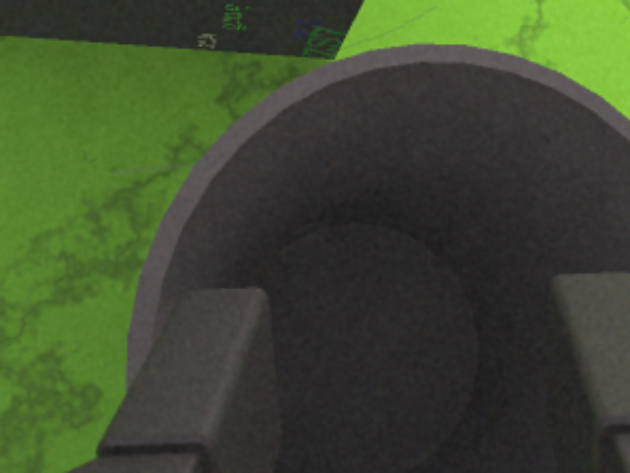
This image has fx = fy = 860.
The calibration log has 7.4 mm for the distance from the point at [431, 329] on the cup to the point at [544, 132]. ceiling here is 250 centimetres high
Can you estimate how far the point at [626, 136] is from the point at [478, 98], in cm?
2.5 centimetres.
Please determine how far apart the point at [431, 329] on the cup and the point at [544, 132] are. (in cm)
It looks closer to 7.4 centimetres, so I'd double-check that 7.4 mm.
